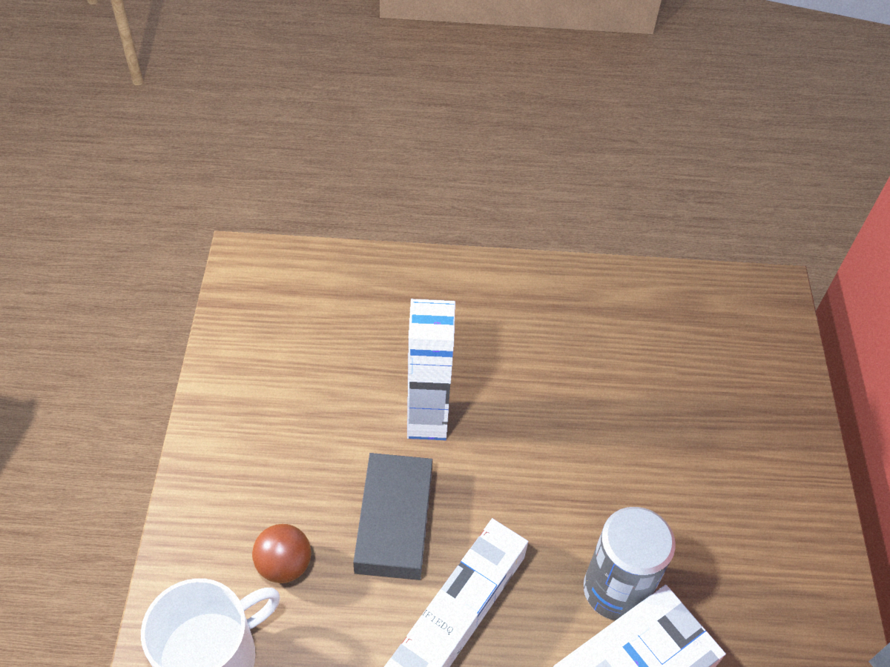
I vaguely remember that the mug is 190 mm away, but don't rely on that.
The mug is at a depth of 972 mm.
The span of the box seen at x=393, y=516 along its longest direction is 126 mm.
